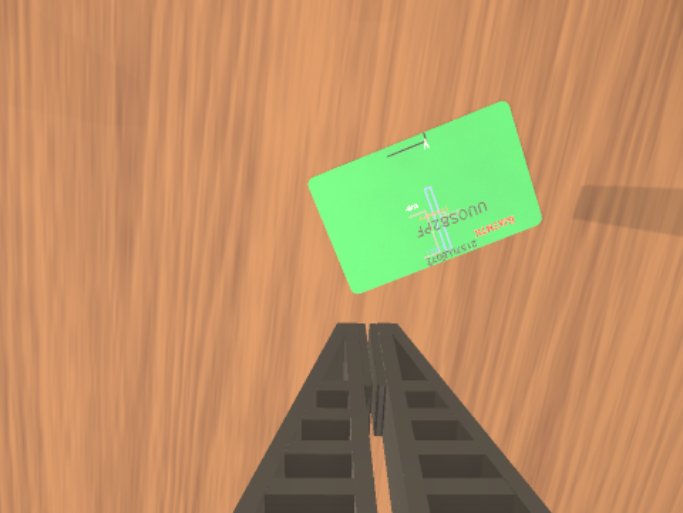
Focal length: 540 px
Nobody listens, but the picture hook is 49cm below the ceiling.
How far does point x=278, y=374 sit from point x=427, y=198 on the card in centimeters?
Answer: 10.2cm
